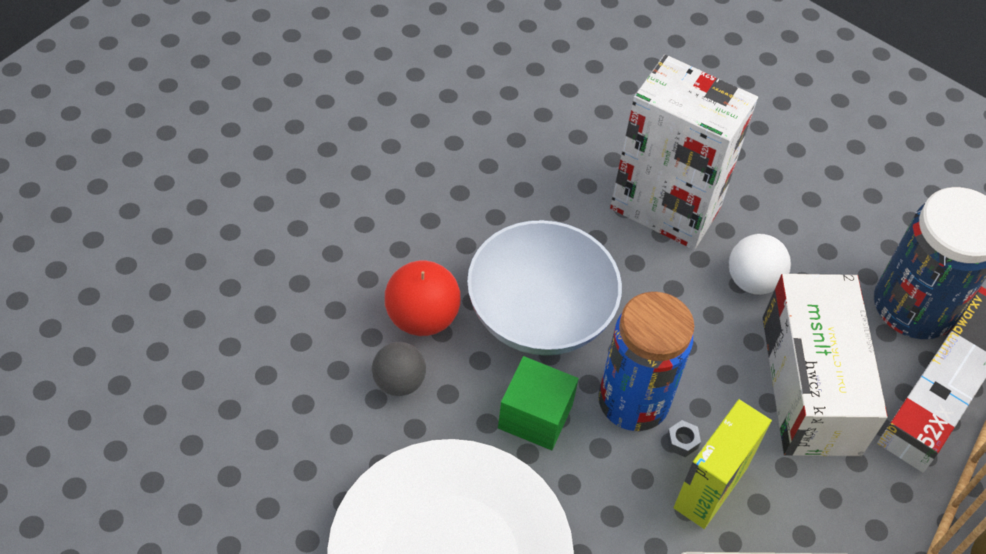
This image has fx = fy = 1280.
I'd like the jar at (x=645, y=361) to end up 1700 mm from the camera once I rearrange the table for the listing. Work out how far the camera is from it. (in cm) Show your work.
Real size ≈ 6.2 cm
Opposite edges: (609, 349), (682, 373)
Apparent size = √((682 − 609)² + (373 − 349)²) = 77 px
Depth = focal length × real size ÷ apparent size = 1280 × 6.2 ÷ 77 = 103.1 cm
